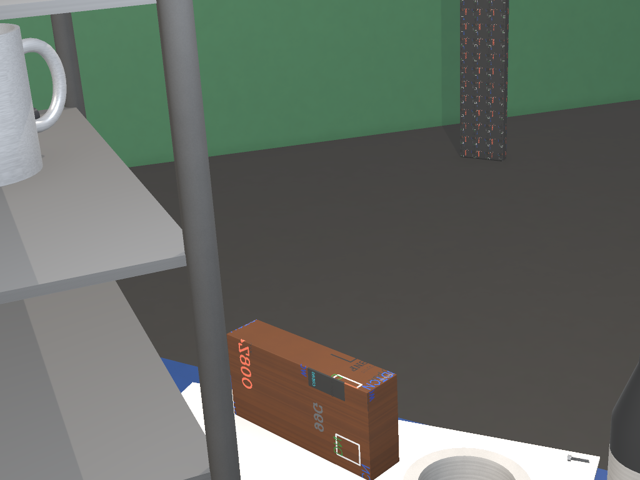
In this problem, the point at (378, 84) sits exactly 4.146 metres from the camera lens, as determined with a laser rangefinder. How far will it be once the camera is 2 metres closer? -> That comes to 2.146 metres.
